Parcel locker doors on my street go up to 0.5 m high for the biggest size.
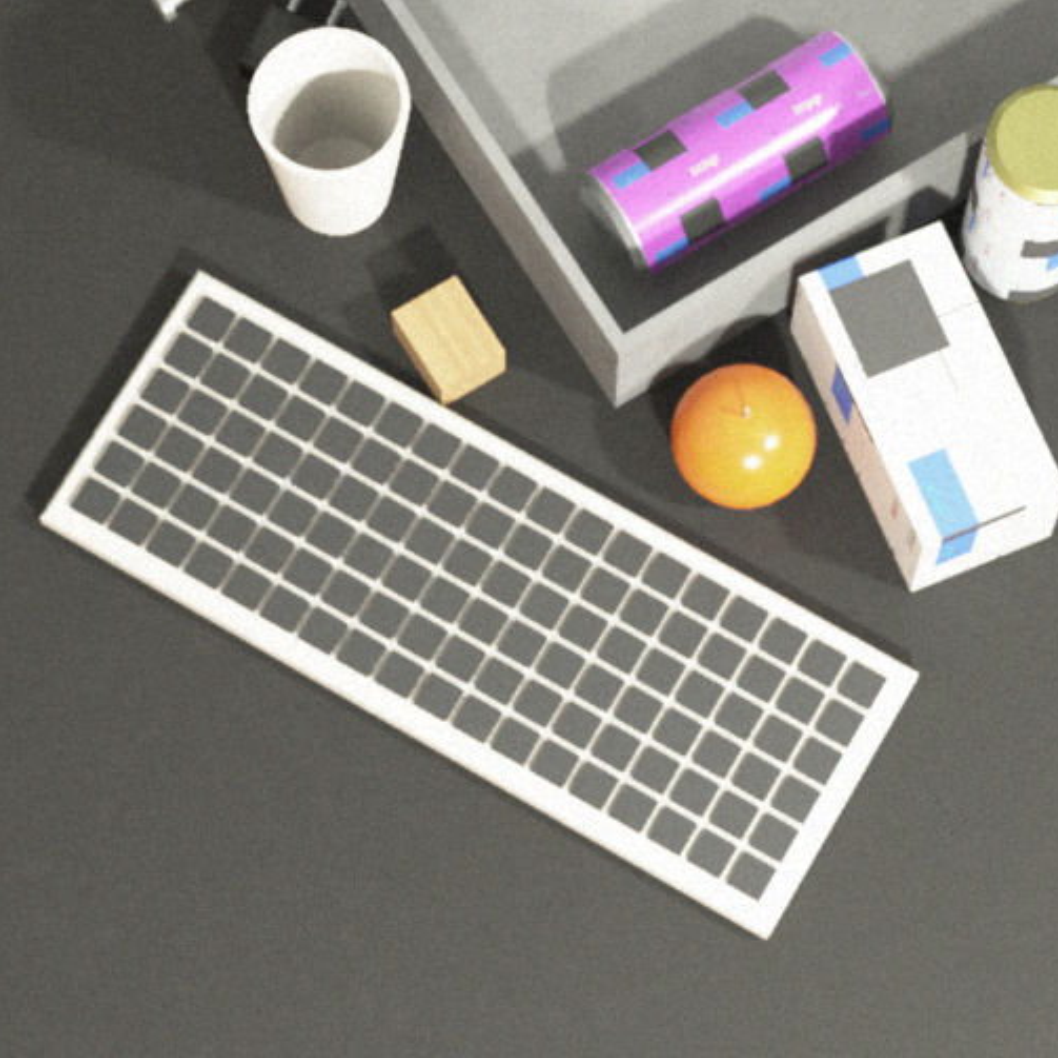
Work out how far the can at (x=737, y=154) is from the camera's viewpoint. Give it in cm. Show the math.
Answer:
Real size ≈ 5.2 cm
Edges: (708, 102), (768, 206)
Size in pixels = √((768 - 708)² + (206 - 102)²) = 120 px
Focal length ≈ 4890 px
Depth = focal length · real size / size in pixels = 4890 · 5.2 / 120 = 211.9 cm
